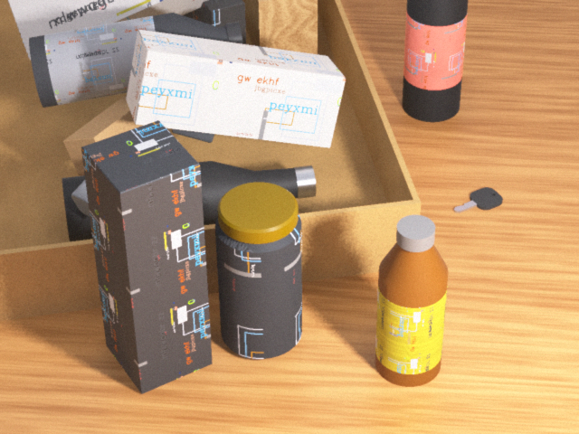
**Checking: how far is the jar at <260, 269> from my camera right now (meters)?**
1.15

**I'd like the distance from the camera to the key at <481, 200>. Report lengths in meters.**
1.38

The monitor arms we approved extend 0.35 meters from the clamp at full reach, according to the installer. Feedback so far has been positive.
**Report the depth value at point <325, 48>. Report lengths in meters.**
1.59

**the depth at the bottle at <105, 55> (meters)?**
1.38

